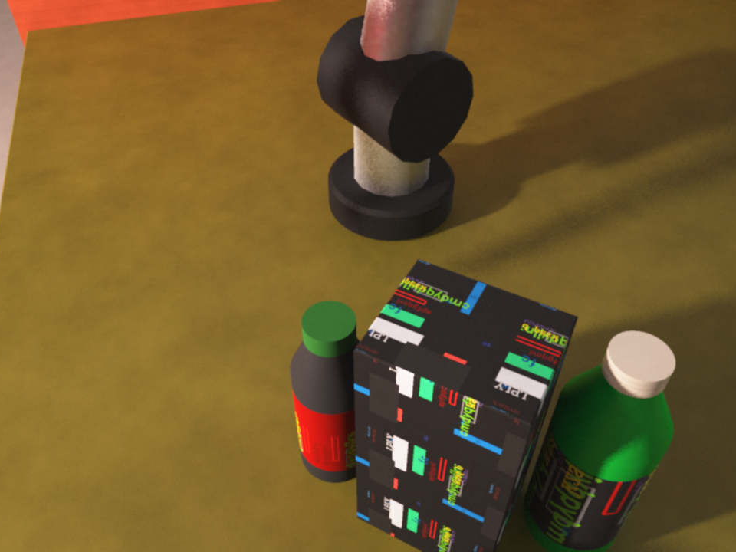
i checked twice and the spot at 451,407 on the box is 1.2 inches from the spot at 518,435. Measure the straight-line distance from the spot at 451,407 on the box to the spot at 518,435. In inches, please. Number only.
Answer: 1.2
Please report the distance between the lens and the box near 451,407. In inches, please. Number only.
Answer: 11.9
